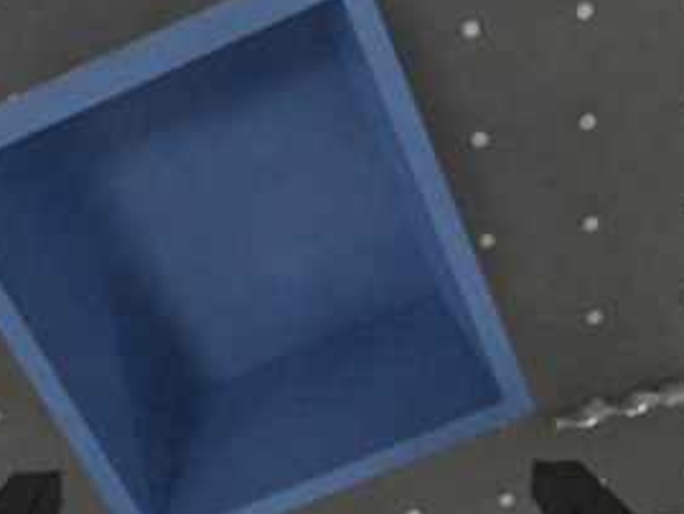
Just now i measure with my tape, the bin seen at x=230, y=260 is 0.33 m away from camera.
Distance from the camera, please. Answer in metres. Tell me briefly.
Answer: Based on your figure, 0.33 m.
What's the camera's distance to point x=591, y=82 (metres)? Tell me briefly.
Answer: 0.323 m.
